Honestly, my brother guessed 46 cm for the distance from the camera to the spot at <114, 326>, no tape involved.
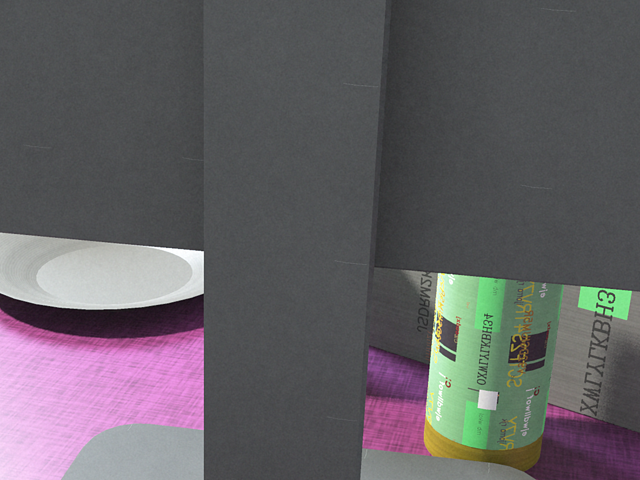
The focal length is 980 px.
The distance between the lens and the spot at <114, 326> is 61 cm.
